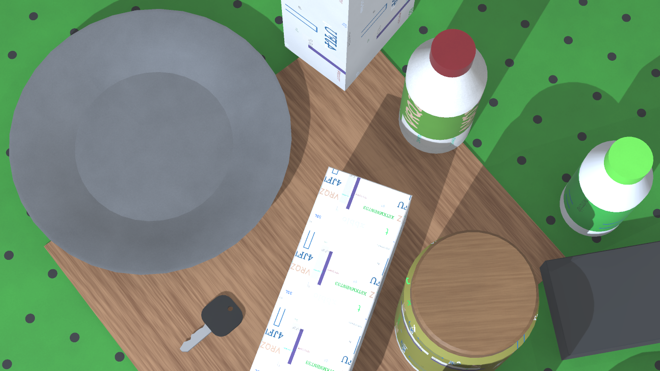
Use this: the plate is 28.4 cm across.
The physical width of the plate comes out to 28.4 cm.
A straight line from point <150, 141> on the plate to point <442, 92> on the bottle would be 31.9 cm long.
